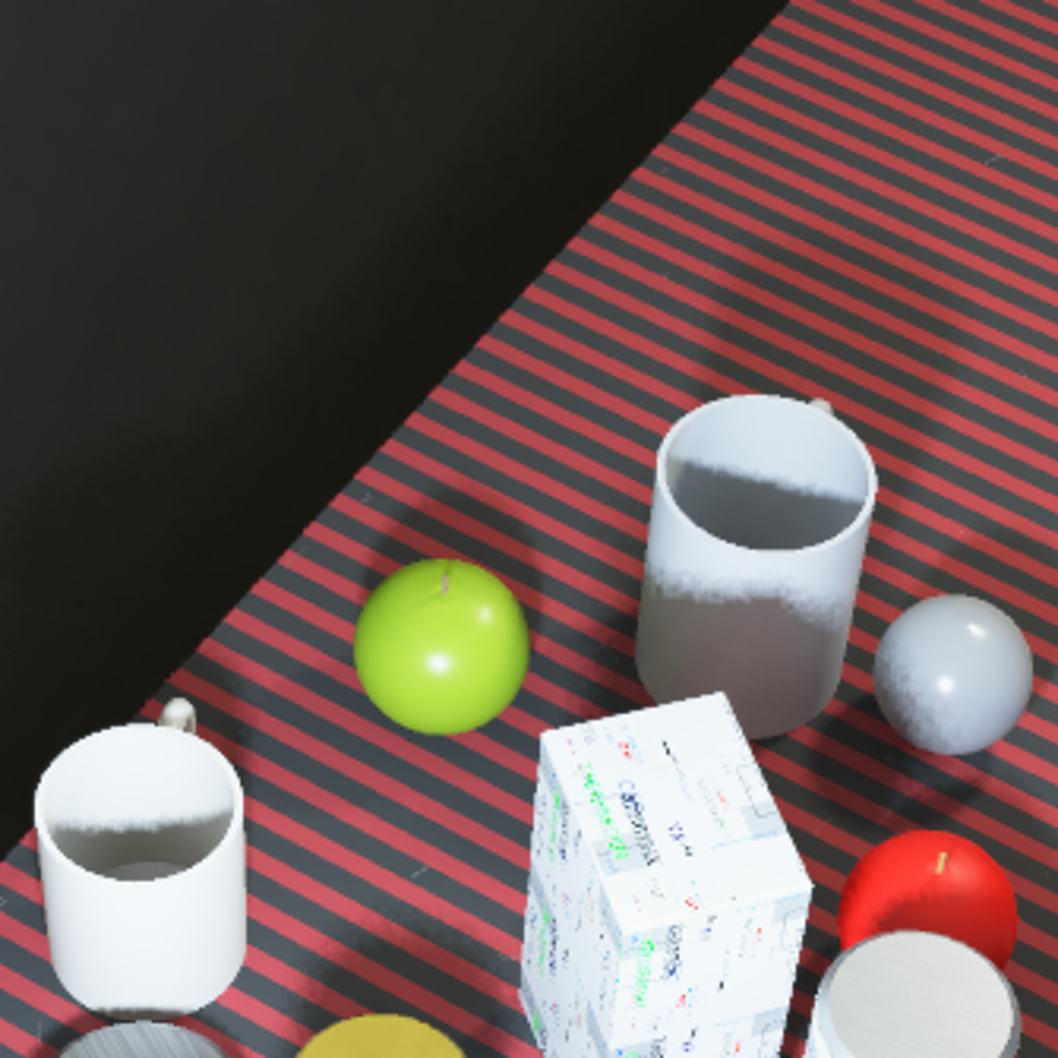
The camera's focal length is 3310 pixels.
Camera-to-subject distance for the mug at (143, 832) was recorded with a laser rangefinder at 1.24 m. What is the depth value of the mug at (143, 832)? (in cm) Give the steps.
Depth = 124.0 cm (as stated)
No estimate is needed, so the answer is 124.0 cm.
